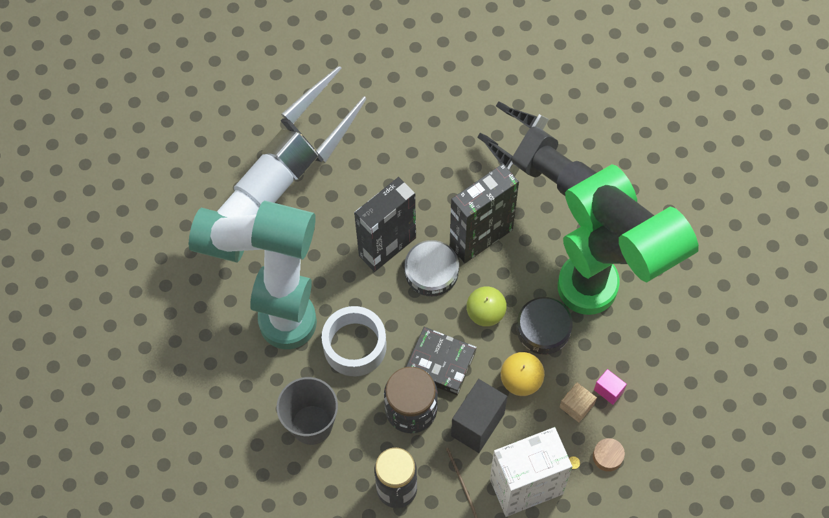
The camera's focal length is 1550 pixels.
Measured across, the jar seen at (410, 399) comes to 0.08 m.
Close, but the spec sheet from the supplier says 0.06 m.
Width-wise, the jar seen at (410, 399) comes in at 0.06 m.
